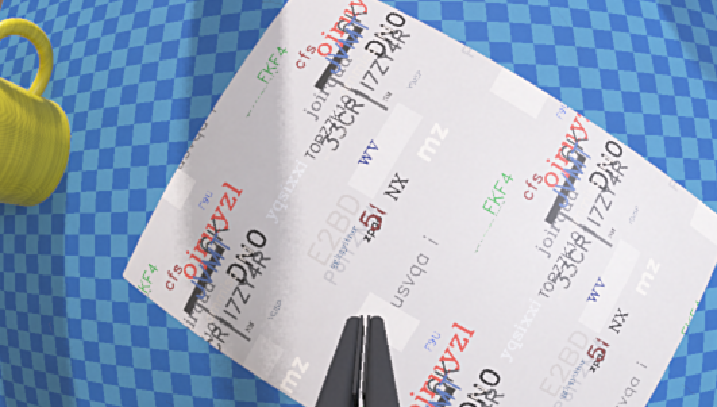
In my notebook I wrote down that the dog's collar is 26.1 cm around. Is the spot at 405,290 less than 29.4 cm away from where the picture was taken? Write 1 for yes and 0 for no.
1
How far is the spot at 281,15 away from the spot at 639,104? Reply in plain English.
The straight-line distance between the spot at 281,15 and the spot at 639,104 is 21.3 cm.
